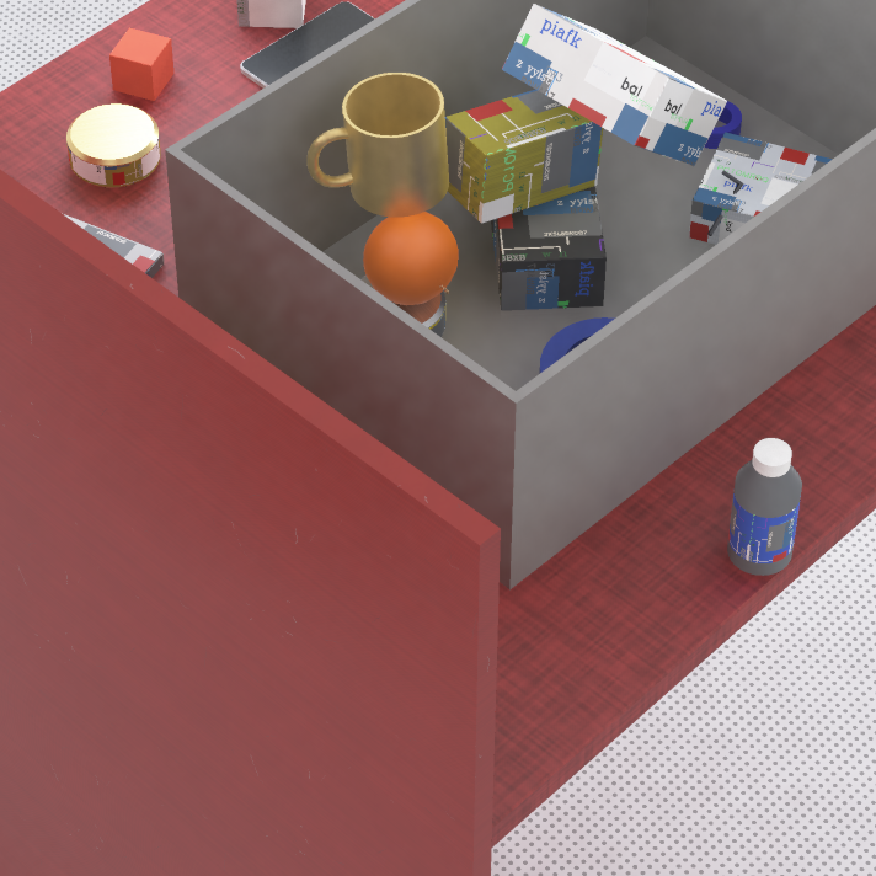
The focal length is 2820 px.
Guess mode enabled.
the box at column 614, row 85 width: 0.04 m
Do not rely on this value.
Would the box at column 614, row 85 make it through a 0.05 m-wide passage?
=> no
